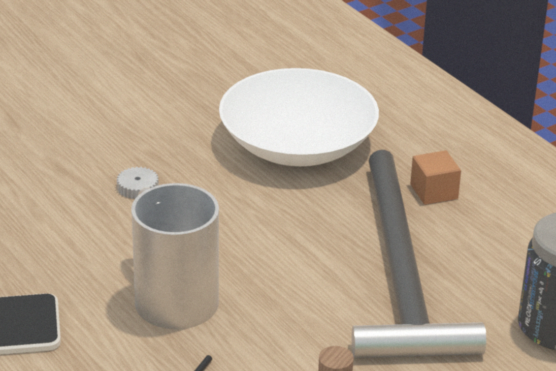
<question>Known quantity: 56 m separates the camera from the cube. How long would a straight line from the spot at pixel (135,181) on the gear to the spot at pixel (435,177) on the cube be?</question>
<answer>0.3 m</answer>
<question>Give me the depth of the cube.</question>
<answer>Roughly 1.5 m. The 56 m figure must have the wrong number or unit.</answer>
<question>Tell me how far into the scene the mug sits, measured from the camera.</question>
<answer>1.4 m</answer>
